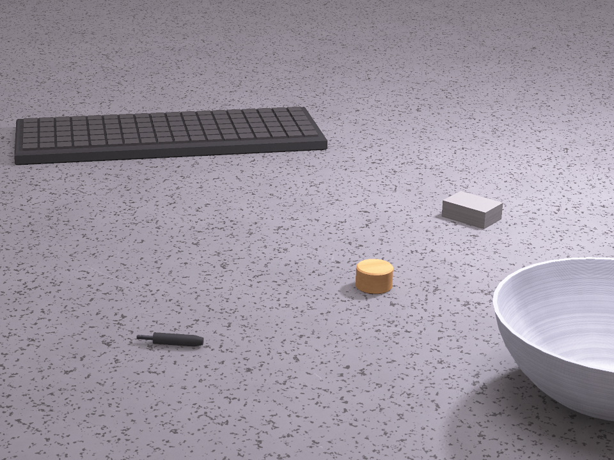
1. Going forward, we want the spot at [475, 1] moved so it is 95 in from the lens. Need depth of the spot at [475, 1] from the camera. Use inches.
85.6 in
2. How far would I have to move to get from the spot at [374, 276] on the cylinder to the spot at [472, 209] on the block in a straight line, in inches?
7.6 in
